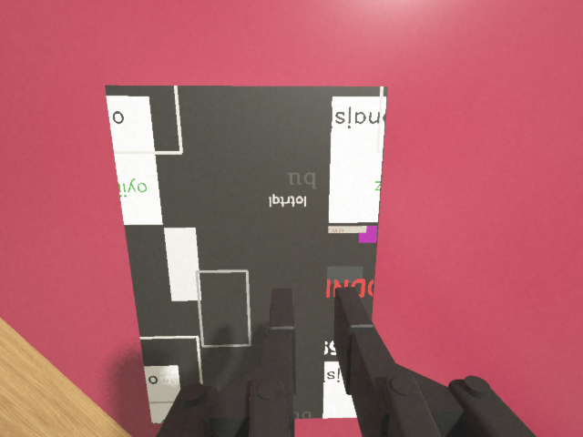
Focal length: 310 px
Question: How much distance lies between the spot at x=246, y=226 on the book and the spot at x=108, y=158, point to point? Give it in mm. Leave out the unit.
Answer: 95

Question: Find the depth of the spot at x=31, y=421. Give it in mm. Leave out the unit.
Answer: 1167

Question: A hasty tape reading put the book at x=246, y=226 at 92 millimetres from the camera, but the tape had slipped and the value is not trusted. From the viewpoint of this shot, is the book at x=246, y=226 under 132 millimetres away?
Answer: no

